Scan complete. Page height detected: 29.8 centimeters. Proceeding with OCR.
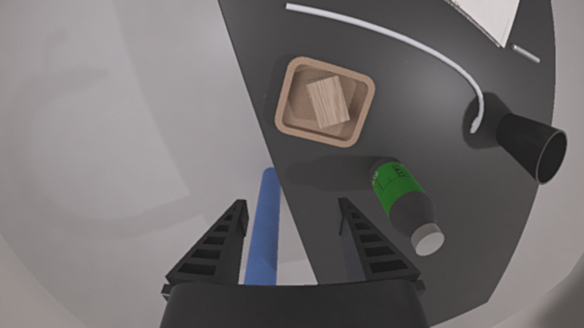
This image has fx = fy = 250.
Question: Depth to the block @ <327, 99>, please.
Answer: Around 23.7 centimeters.

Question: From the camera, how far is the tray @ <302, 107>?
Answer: Around 27.1 centimeters.

